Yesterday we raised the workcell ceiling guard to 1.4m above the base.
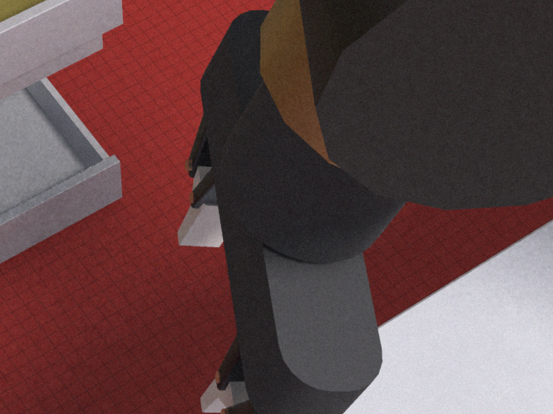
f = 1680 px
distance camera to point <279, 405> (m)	0.556
